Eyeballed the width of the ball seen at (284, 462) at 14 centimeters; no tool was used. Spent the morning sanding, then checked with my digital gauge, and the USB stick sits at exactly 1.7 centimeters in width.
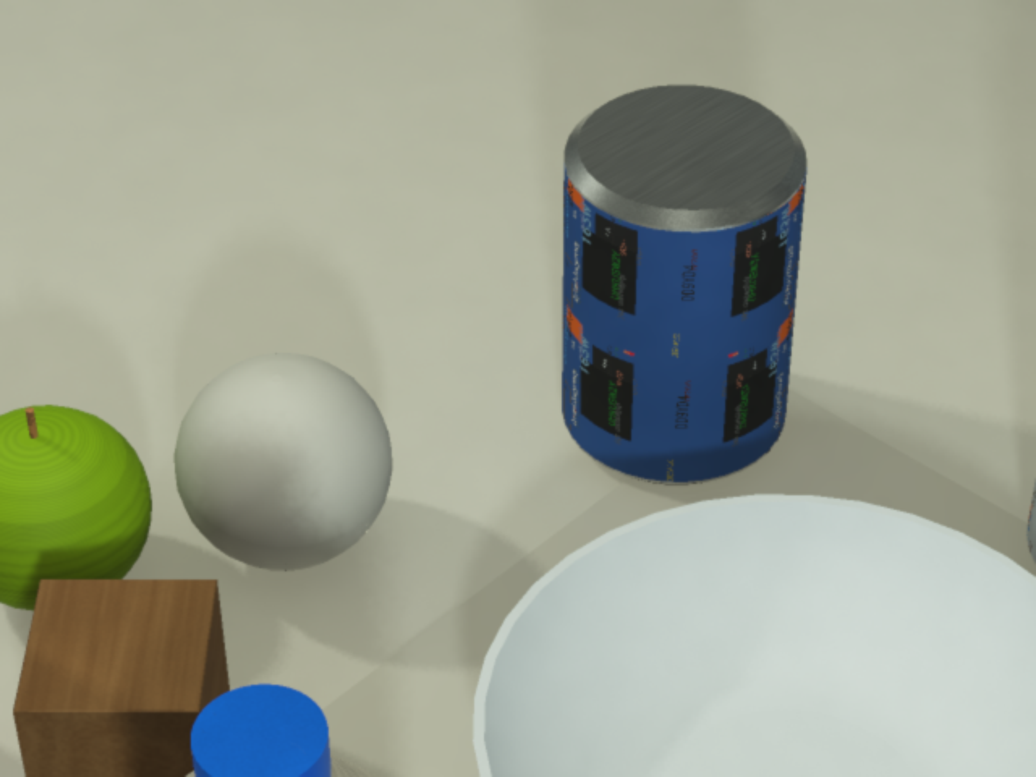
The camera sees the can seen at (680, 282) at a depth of 76 centimeters.
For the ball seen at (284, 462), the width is 6 centimeters.
